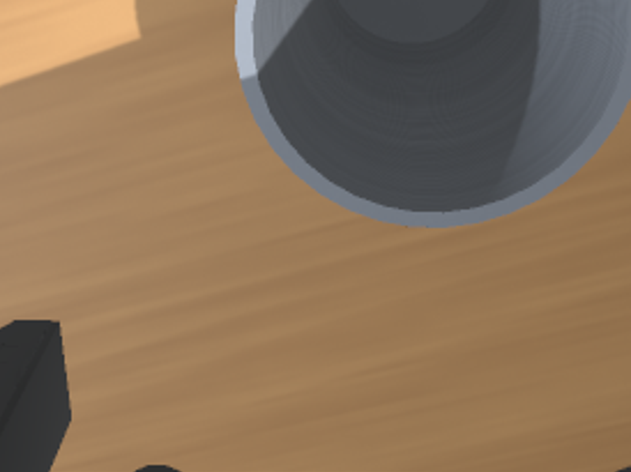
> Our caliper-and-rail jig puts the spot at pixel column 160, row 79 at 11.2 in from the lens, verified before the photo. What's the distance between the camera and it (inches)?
11.2
